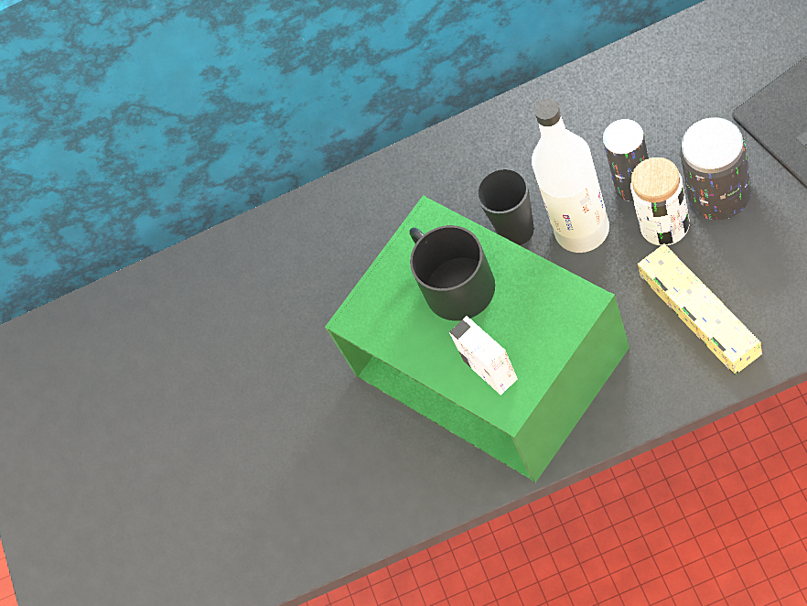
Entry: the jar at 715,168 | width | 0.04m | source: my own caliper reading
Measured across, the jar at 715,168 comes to 0.04m.
